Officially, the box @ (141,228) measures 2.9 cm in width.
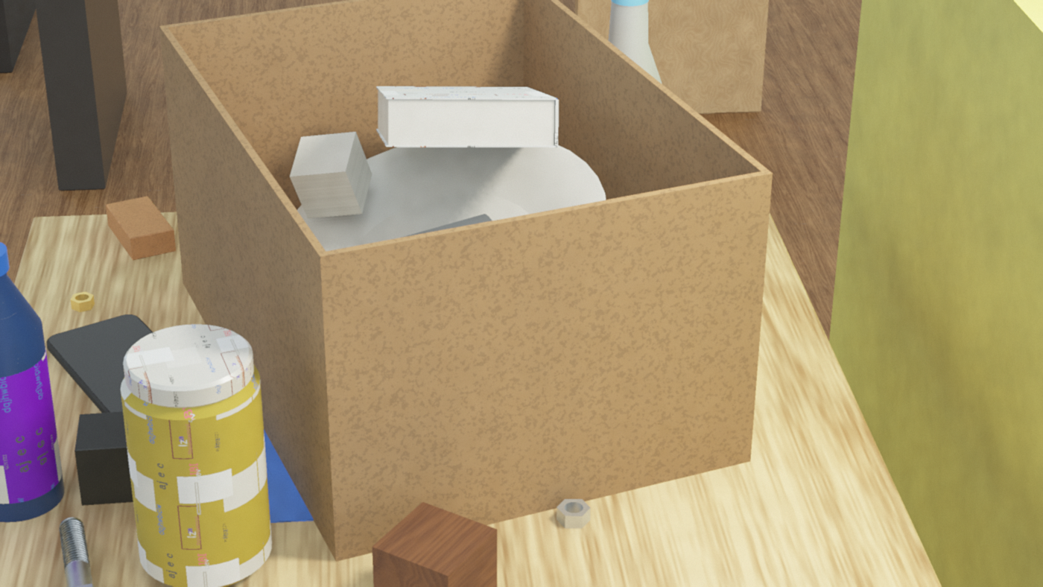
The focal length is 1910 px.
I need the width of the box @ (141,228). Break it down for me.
True span ≈ 2.9 cm (from the question)
Answer: 2.9 cm
